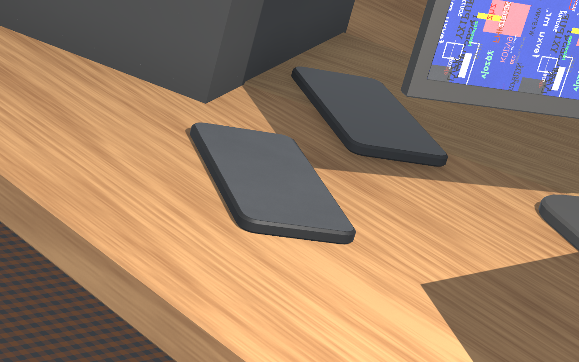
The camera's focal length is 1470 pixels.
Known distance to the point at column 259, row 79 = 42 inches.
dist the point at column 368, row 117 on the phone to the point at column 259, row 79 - 3.7 inches
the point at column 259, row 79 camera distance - 42 inches
